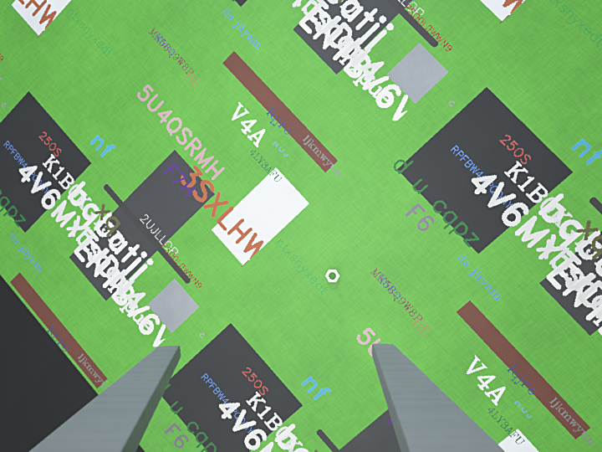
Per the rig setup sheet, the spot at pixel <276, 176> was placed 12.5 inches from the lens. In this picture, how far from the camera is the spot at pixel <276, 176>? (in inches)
12.5 inches.
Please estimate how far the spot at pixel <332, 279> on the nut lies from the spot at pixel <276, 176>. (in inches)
3.9 inches.
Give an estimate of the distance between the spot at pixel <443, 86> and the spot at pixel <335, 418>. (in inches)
11.2 inches.
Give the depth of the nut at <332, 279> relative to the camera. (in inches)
12.1 inches.
